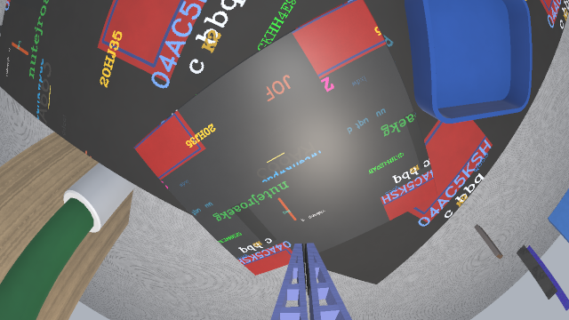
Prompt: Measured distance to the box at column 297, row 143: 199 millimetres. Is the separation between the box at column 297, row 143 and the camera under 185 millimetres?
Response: no

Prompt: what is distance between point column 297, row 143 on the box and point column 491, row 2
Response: 352 millimetres

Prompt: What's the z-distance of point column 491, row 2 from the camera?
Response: 197 millimetres

